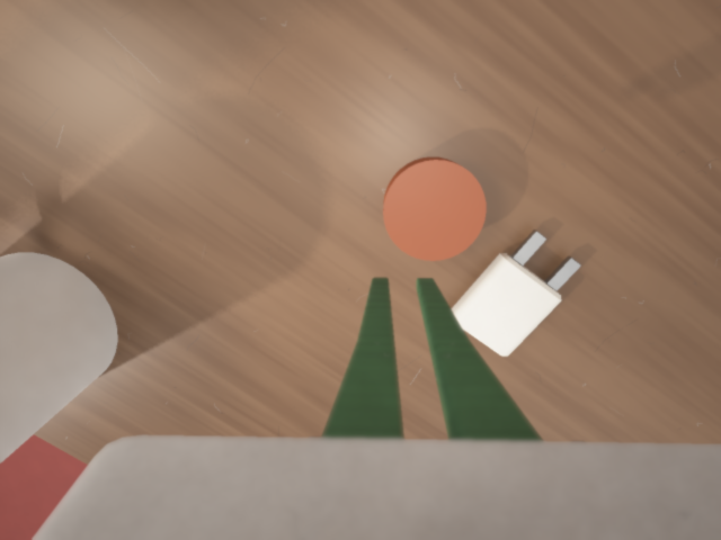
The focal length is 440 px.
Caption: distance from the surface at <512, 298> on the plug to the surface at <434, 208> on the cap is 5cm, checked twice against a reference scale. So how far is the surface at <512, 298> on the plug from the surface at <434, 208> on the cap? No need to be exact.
5cm
